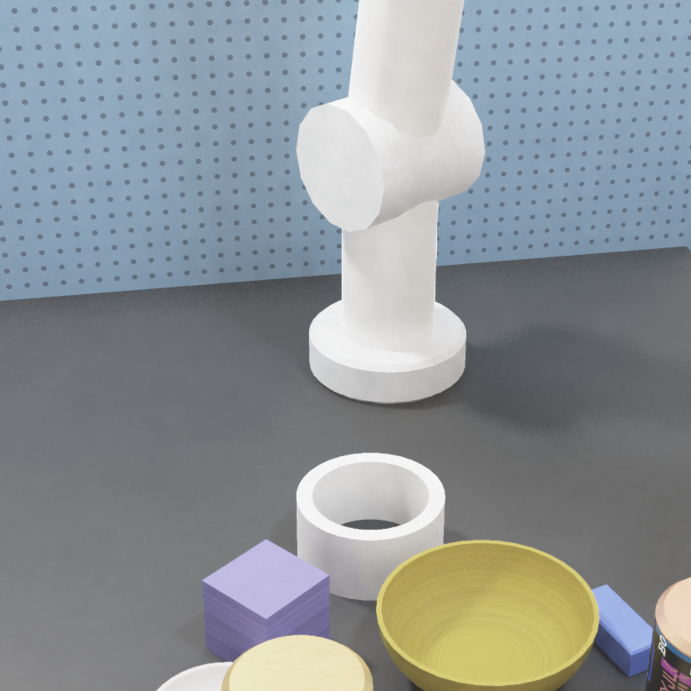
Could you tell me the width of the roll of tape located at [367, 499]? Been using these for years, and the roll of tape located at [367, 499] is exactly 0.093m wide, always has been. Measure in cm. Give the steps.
Actual size = 9.3 cm (your figure)
No estimate is needed, so the answer is 9.3 cm.
